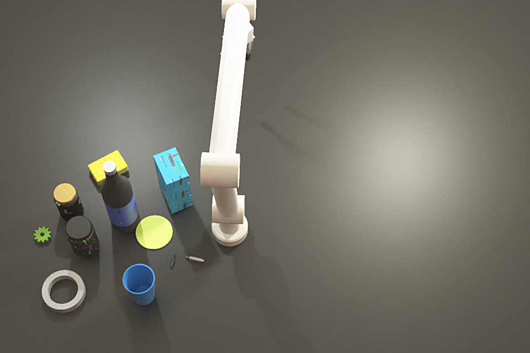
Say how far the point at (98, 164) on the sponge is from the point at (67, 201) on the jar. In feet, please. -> 0.6 feet
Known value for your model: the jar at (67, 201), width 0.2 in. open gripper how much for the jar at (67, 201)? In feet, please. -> 0.2 in can't be right. It looks like about 0.2 feet.
